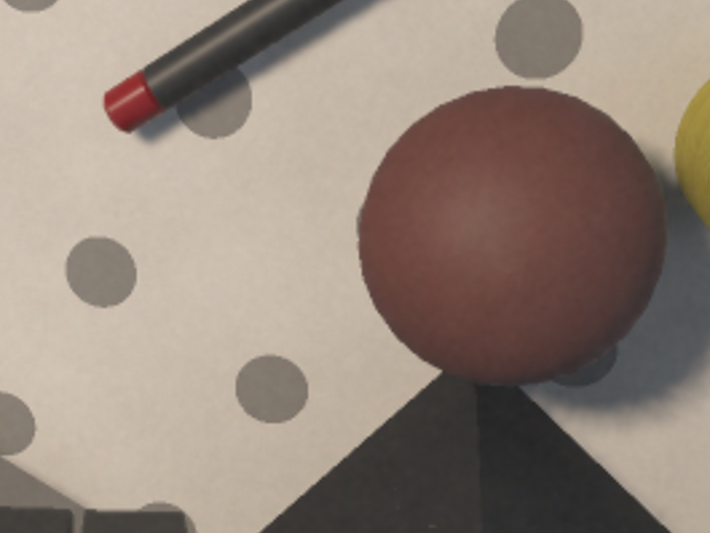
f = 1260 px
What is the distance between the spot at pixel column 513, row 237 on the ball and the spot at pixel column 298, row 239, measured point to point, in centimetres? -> 6.1 cm
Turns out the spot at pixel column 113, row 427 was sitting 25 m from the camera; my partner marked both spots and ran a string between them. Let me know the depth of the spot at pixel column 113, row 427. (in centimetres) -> Roughly 25 cm. The 25 m figure must have the wrong number or unit.
